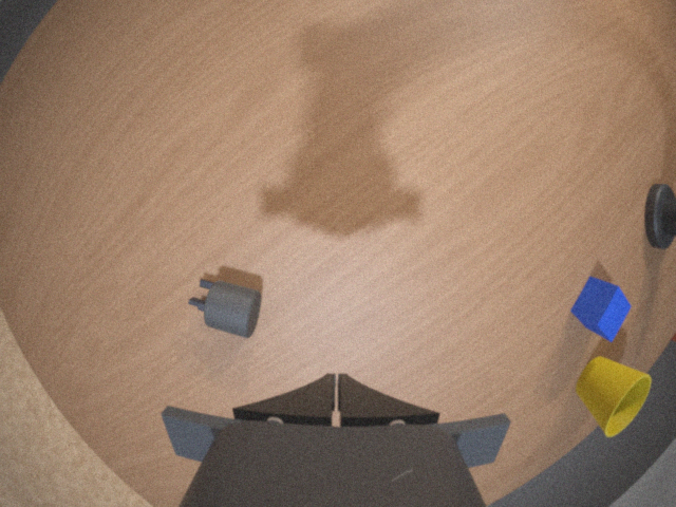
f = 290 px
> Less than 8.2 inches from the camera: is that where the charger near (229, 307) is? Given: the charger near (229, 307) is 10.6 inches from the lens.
No
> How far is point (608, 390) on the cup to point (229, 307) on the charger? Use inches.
It comes to 20.9 inches.
